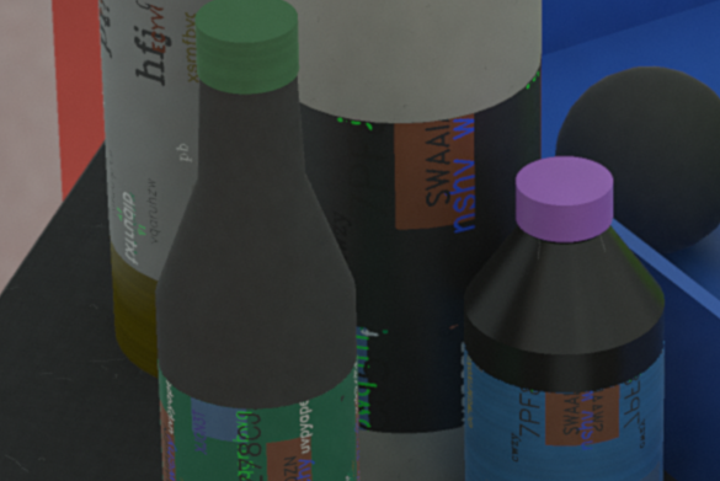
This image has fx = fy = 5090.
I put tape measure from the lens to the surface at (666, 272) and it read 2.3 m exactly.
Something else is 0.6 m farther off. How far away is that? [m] 2.9
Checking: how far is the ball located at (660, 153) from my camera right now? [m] 2.45
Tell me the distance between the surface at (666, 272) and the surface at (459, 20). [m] 0.19
